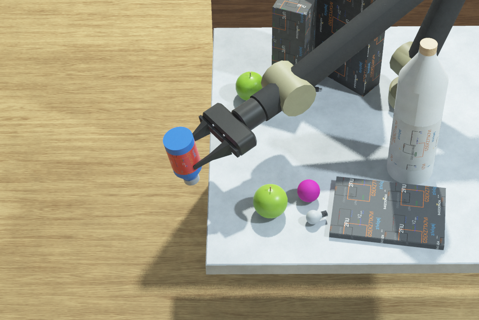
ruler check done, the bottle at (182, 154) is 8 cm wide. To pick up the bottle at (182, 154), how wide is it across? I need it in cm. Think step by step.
Actual size = 8.0 cm (your figure)
Answer: 8.0 cm
